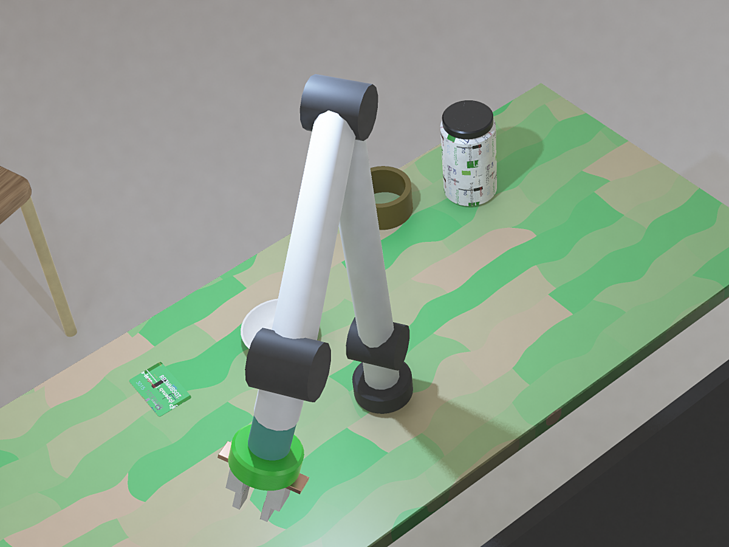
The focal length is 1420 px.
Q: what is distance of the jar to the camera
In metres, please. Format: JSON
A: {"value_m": 2.12}
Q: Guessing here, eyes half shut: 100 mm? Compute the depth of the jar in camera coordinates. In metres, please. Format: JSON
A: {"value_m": 2.12}
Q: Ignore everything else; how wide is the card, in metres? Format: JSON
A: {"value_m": 0.05}
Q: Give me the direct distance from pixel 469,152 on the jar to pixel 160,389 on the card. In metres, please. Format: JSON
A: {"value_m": 0.57}
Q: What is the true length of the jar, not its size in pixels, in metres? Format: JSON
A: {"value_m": 0.16}
